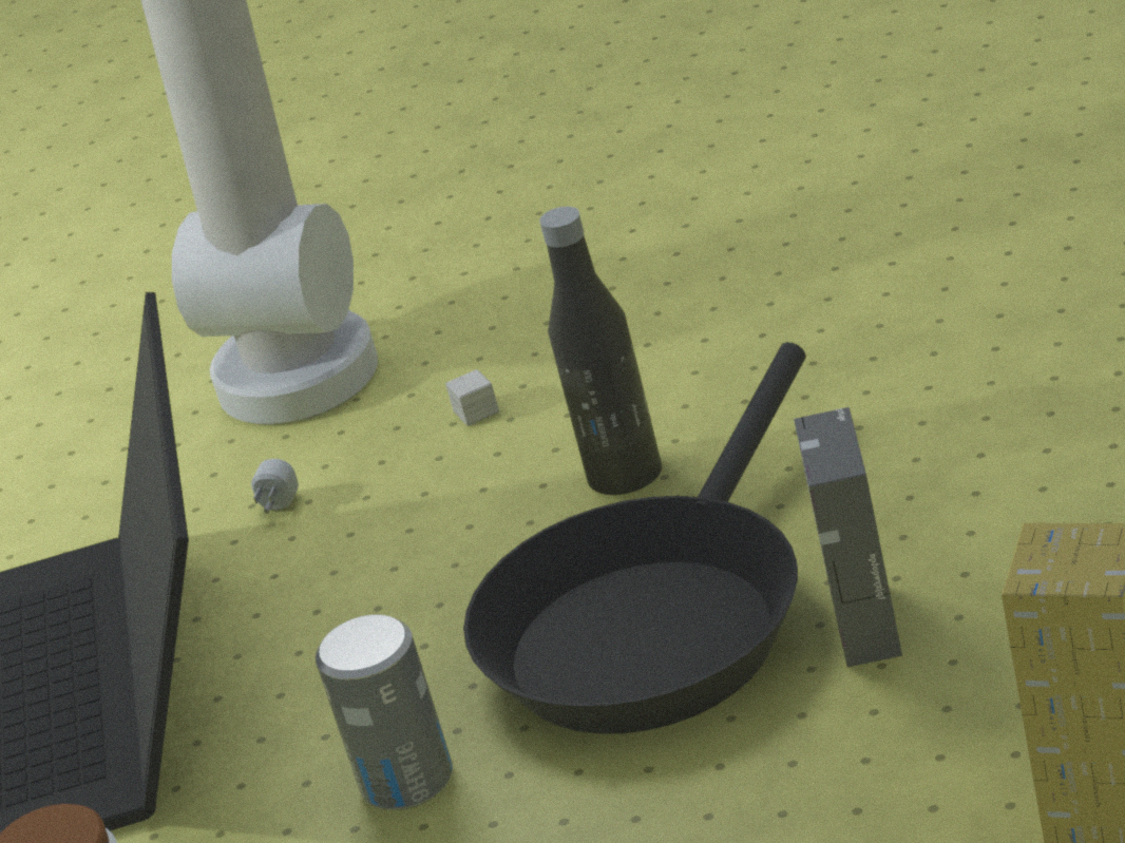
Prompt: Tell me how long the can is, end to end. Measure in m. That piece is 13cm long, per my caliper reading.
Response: 0.13 metres end to end.

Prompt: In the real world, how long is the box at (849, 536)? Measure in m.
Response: 0.17 metres end to end.

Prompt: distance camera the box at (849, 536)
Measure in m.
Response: That's 1.83 metres.

